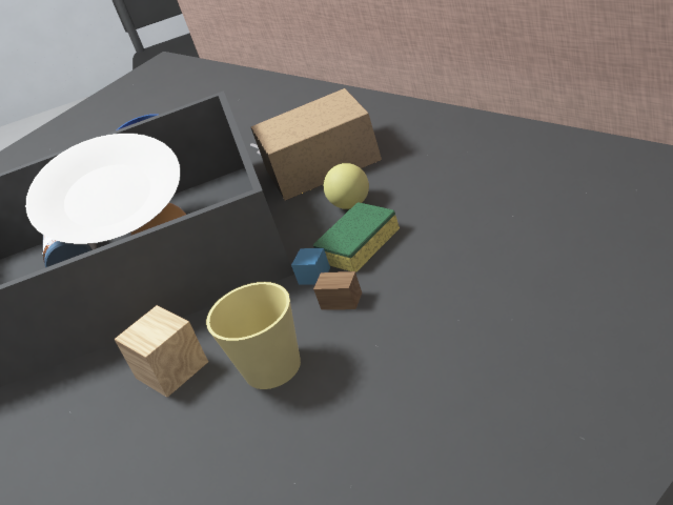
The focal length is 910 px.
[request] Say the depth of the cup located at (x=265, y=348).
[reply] 88.3 cm
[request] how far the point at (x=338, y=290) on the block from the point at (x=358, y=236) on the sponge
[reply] 9.5 cm
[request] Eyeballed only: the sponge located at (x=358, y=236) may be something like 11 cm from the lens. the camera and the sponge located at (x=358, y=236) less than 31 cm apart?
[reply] nope
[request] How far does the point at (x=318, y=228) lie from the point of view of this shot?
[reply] 113.5 cm
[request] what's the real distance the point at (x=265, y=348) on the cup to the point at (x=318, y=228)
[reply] 28.4 cm
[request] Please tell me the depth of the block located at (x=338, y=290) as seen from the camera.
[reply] 97.8 cm
